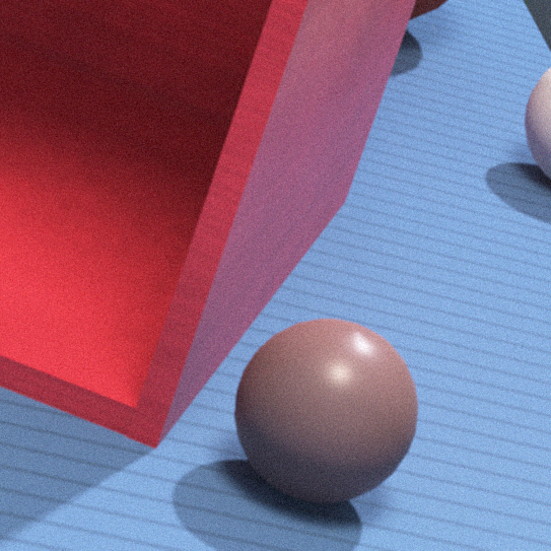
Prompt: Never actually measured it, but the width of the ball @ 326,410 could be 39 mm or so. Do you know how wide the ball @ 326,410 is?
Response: Around 35 mm across.

